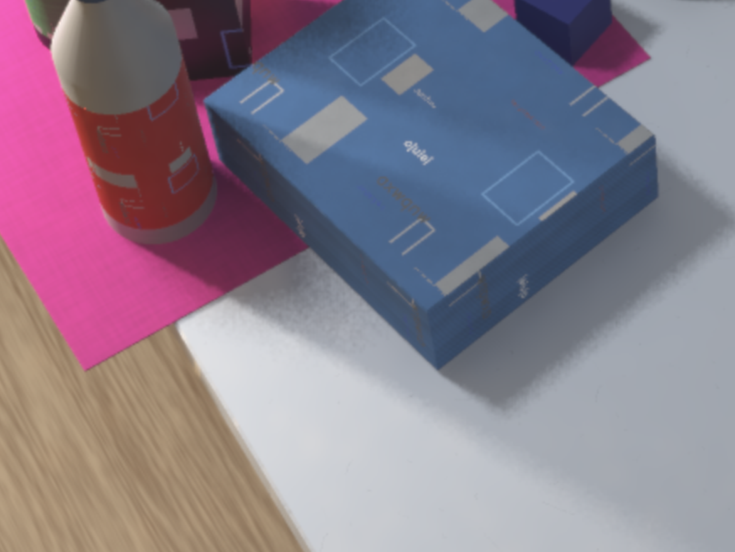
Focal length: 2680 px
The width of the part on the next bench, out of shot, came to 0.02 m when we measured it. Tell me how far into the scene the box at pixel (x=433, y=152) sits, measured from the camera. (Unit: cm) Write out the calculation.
Real span ≈ 20.6 cm
Endpoints: (308, 23), (563, 270)
Span in the image = √((563 - 308)² + (270 - 23)²) = 355 px
Distance from the camera = focal length · real span / span in the image = 2680 · 20.6 / 355 = 155.5 cm
